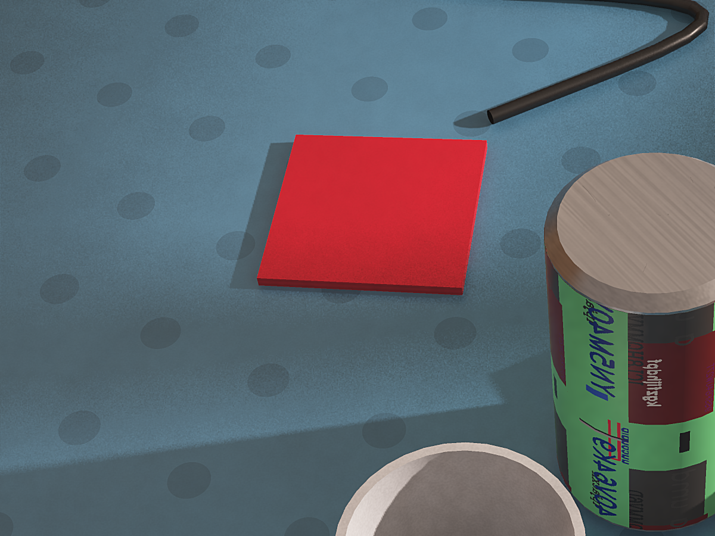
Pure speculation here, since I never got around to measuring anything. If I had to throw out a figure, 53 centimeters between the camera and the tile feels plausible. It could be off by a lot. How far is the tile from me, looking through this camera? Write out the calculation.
True size ≈ 8.2 cm
Edges: (275, 208), (475, 217)
Apparent size = √((475 - 275)² + (217 - 208)²) = 200 px
Focal length ≈ 1740 px
Distance from the camera = focal length · true size / apparent size = 1740 · 8.2 / 200 = 71.3 cm
